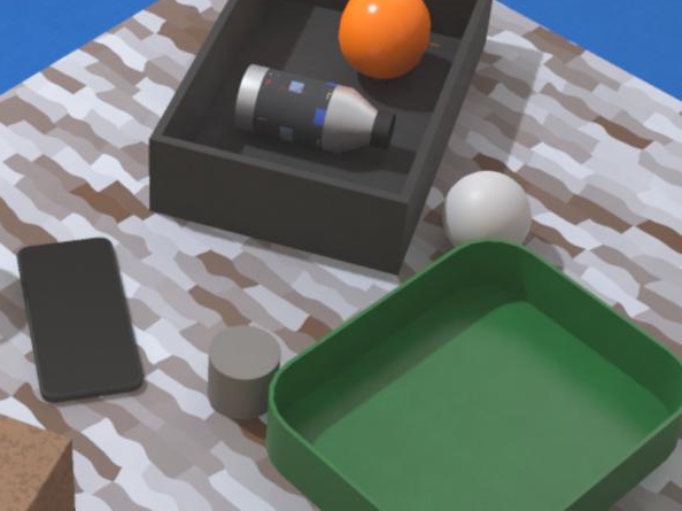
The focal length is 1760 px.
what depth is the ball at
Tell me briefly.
In camera coordinates, the ball has a depth of 1.29m.
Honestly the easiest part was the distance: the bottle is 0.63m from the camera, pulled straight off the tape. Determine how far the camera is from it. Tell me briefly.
Along the camera's viewing axis, the bottle is 0.63m out.
